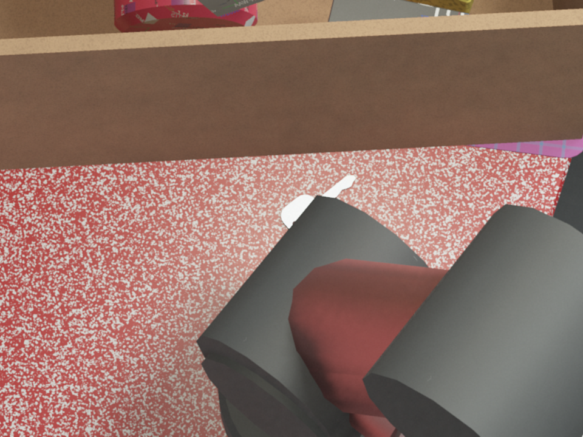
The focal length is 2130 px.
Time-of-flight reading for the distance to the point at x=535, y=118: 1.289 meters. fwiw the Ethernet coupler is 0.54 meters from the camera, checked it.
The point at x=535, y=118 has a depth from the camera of 1.289 meters.
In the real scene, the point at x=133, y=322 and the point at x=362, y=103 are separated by 0.192 meters, point to point.
